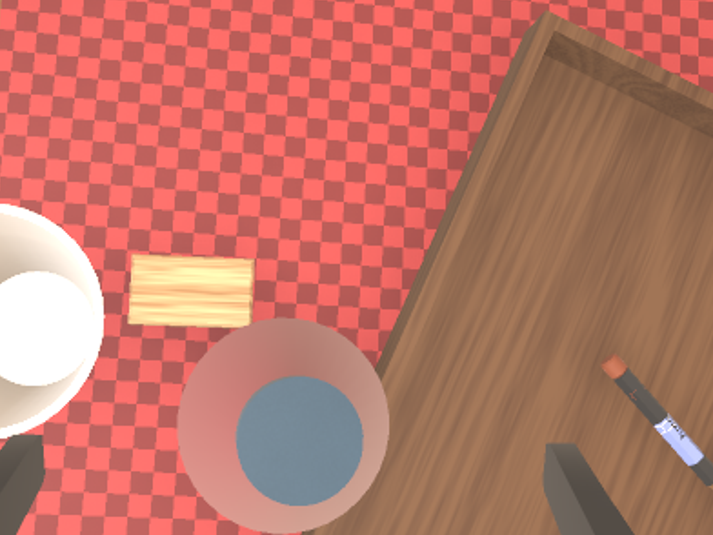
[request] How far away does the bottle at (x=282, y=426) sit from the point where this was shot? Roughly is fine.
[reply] 0.22 m
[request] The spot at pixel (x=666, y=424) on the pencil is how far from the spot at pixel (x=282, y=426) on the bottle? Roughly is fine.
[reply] 0.24 m
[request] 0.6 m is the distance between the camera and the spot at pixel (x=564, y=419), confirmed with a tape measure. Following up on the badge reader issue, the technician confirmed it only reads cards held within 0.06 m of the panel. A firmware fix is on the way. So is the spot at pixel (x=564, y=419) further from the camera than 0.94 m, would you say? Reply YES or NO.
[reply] NO
